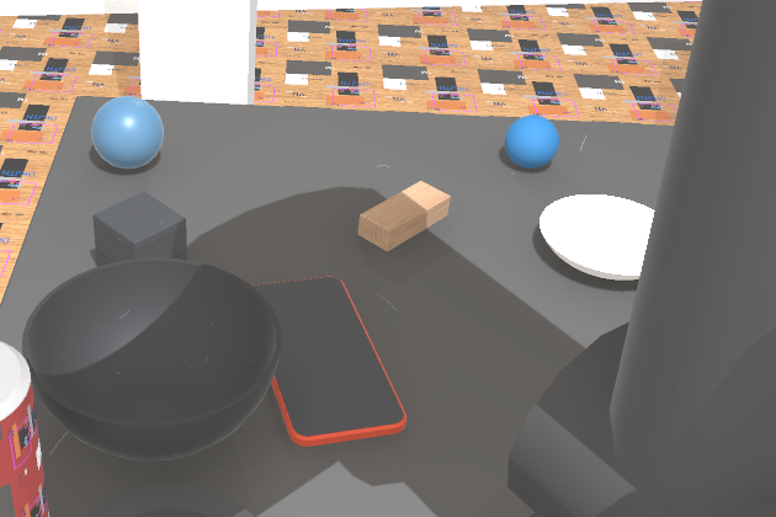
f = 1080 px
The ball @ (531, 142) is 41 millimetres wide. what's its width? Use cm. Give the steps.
Actual span = 4.1 cm (given)
There's nothing to calculate: the width is 4.1 cm.
